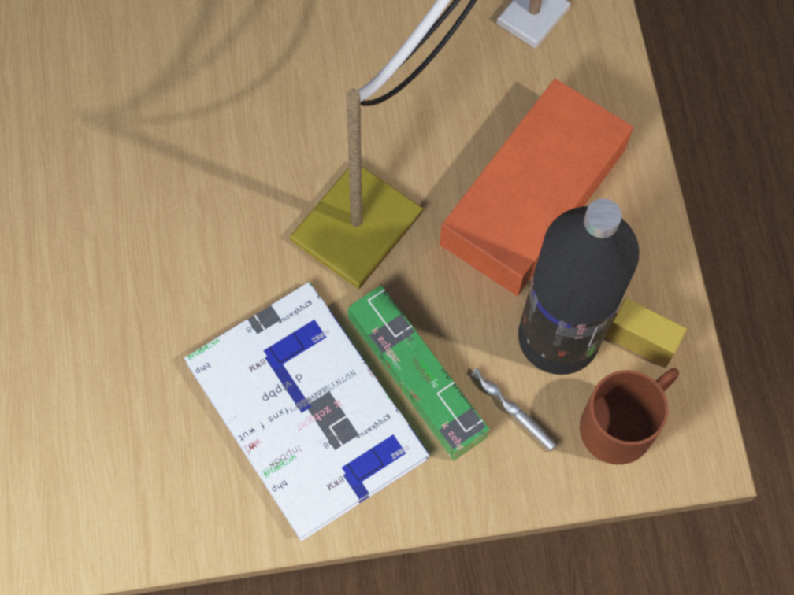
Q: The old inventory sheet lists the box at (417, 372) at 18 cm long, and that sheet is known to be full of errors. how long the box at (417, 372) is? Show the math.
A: Distance from the camera ~ 146.0 cm
Endpoints: (362, 297), (473, 447)
Apparent size = sqrt((473 - 362)**2 + (447 - 297)**2) = 187 px
Focal length ~ 1430 px
Physical size = distance from the camera * apparent size / focal length = 146.0 * 187 / 1430 = 19.1 cm
